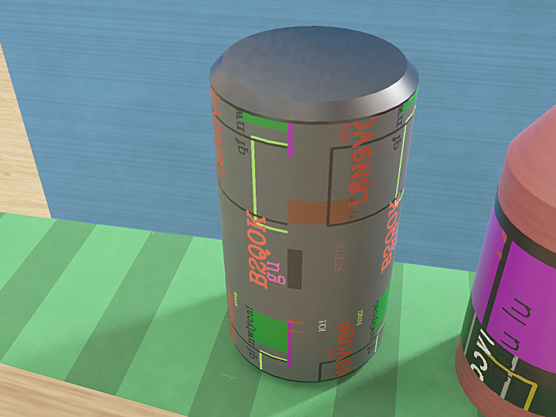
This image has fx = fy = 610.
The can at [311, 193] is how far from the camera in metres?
0.182m.
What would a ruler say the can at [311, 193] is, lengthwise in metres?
0.131m.
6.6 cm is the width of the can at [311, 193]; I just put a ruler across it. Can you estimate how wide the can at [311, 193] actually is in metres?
0.066m.
